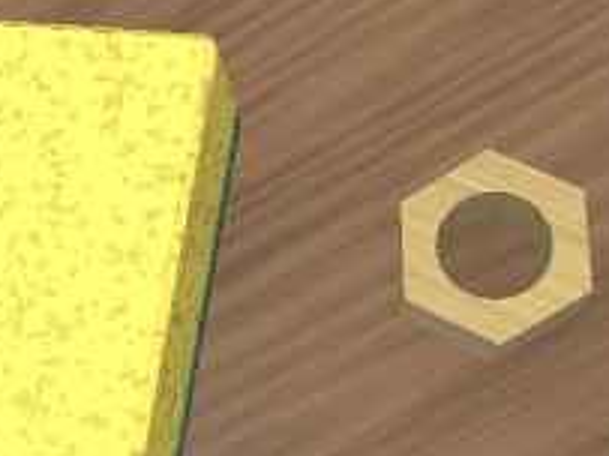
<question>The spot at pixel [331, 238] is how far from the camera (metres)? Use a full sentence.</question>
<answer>The camera sees the spot at pixel [331, 238] at a depth of 0.234 m.</answer>
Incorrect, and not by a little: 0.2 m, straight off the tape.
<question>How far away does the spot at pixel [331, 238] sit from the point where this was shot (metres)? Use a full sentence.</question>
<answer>Measured from the camera, the spot at pixel [331, 238] is 0.2 m away.</answer>
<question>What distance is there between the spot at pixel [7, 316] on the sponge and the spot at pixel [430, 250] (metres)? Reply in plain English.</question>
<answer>Straight-line distance, the spot at pixel [7, 316] on the sponge to the spot at pixel [430, 250]: 0.067 m.</answer>
